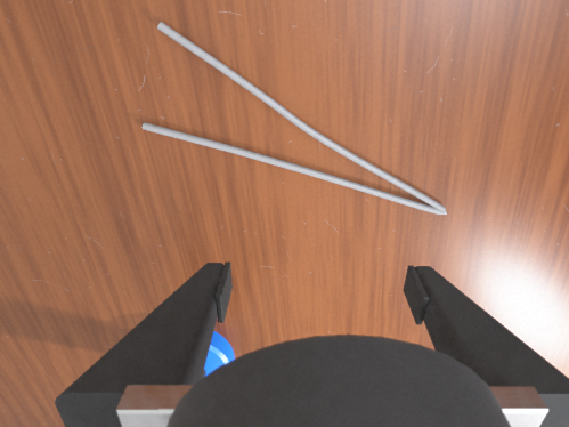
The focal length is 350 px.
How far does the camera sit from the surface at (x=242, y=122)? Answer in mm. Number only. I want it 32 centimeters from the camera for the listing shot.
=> 260
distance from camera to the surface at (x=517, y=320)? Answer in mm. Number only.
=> 349
